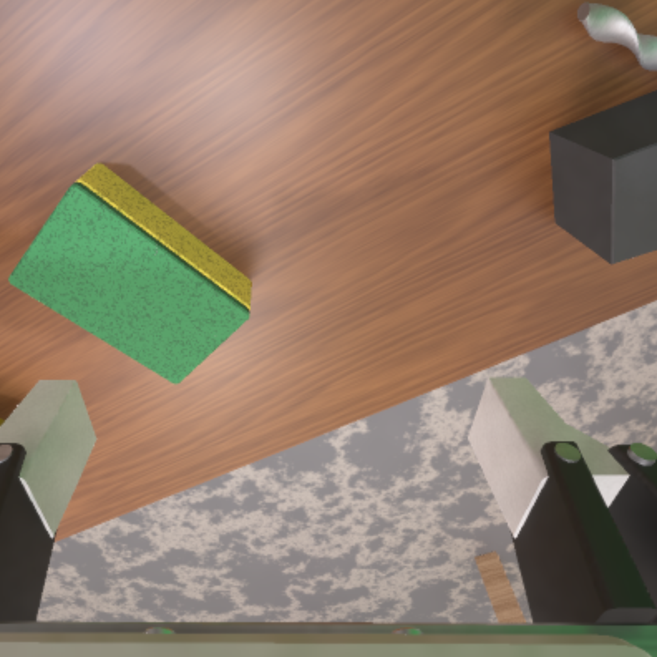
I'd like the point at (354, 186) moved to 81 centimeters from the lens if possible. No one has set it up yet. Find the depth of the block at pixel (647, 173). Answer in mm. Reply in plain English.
Estimated at 210 mm.

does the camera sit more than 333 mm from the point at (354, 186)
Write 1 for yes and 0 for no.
0

